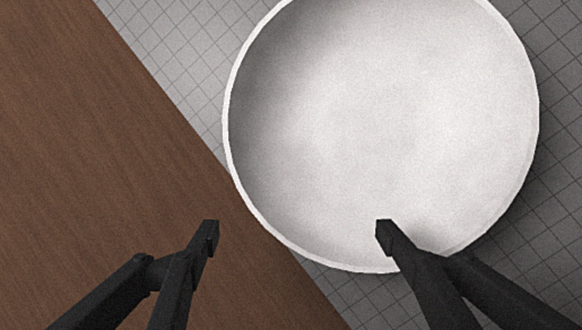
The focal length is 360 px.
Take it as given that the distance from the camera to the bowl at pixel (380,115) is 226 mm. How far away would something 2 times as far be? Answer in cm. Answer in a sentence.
That comes to 45.2cm.
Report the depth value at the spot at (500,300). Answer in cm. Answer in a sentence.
The range from the camera to the spot at (500,300) is 12cm.
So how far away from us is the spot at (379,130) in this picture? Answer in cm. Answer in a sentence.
In camera coordinates, the spot at (379,130) has a depth of 22.7cm.
